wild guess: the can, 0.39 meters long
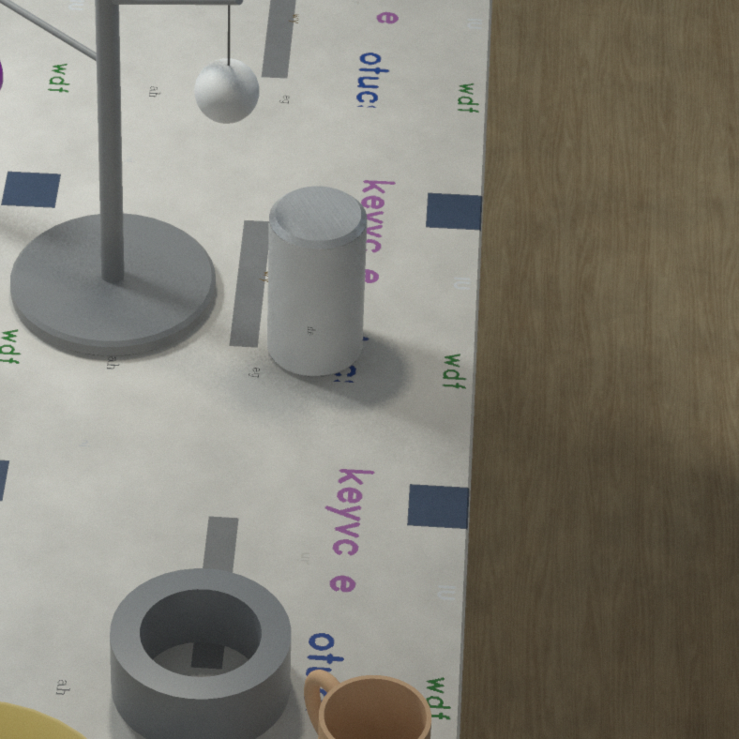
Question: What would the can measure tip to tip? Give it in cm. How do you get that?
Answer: Depth: about 251.5 cm
Endpoints: (312, 376), (319, 187)
Apparent span = sqrt((319 - 312)^2 + (376 - 187)^2) = 189 px
Focal length: about 3690 px
Actual span = depth * apparent span / focal length = 251.5 * 189 / 3690 = 12.9 cm
